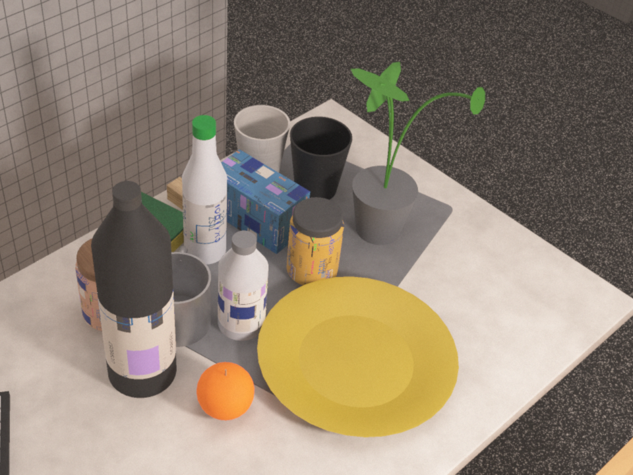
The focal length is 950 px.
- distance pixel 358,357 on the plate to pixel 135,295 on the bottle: 34cm
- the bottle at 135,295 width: 8cm
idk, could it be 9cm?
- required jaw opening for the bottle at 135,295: 8cm
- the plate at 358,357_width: 26cm
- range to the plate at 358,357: 123cm
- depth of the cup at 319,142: 144cm
